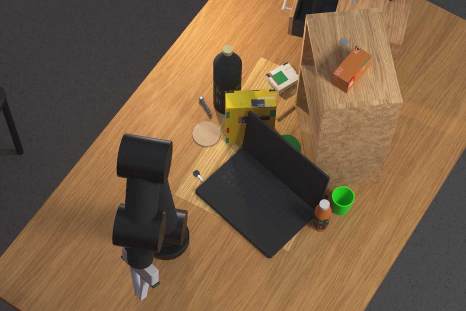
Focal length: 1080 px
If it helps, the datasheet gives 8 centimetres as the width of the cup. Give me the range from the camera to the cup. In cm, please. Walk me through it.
Physical size ≈ 8.0 cm, as given
Opposite edges: (332, 201), (353, 201)
Size in pixels = 353 − 332 = 21 px
Distance = focal length × physical size ÷ size in pixels = 1080 × 8.0 ÷ 21 = 411.4 cm
